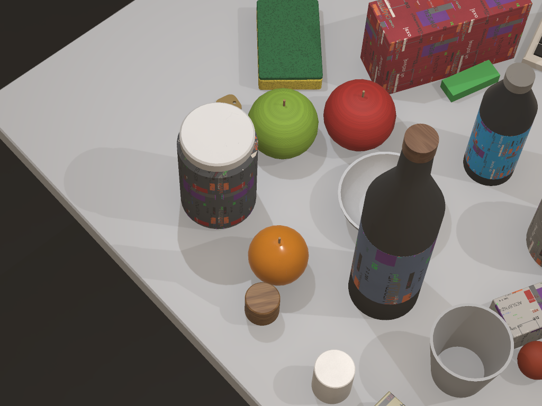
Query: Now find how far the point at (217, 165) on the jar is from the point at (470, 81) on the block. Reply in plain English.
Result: 0.37m
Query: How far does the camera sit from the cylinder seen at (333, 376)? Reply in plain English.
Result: It's roughly 1.21m from the lens.
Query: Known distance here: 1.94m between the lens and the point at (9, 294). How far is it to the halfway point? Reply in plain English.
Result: It works out to 0.97m.
